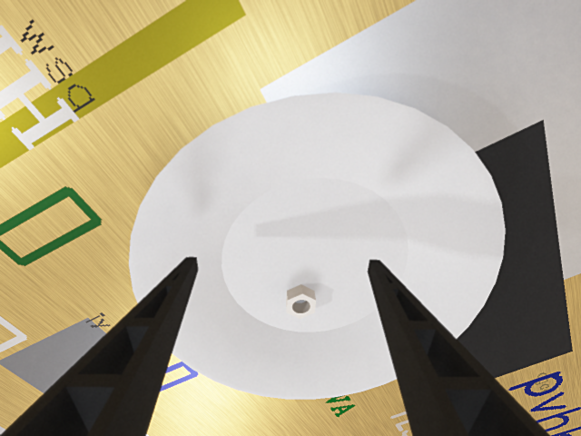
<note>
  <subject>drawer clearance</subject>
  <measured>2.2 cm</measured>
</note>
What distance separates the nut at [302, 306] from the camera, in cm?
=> 15.1 cm
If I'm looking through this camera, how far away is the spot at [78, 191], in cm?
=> 12.5 cm
